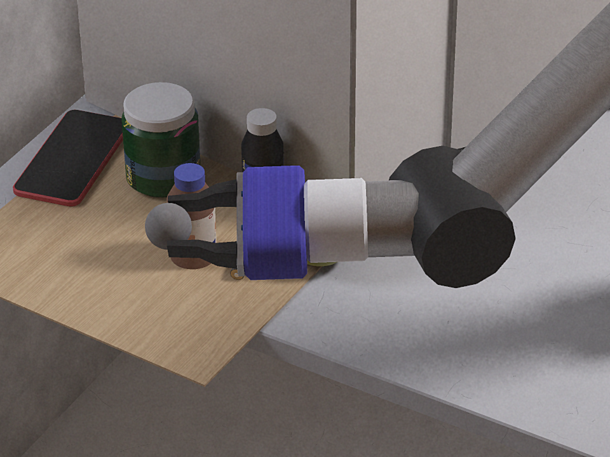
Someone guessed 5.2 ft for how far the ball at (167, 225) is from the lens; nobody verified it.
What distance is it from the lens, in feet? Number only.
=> 5.7
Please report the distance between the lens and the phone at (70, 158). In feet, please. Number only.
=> 7.2
